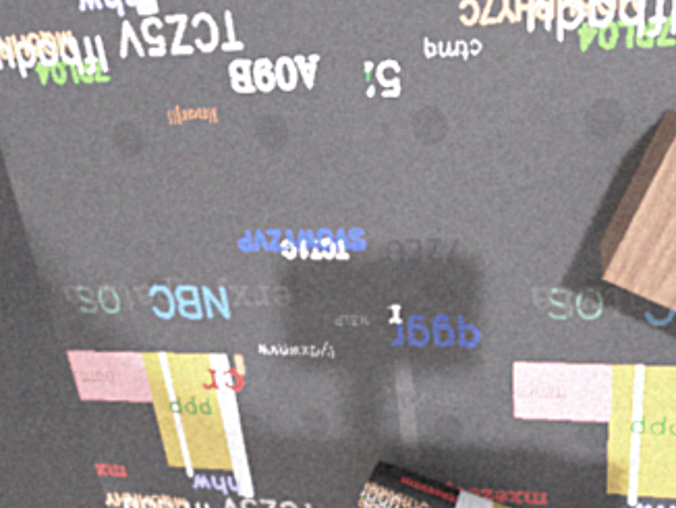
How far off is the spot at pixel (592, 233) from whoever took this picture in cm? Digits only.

20.3

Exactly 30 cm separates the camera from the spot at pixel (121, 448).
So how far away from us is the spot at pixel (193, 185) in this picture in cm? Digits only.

25.3

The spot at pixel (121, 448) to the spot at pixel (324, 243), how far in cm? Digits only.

14.3

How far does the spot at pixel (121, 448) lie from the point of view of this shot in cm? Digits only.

30

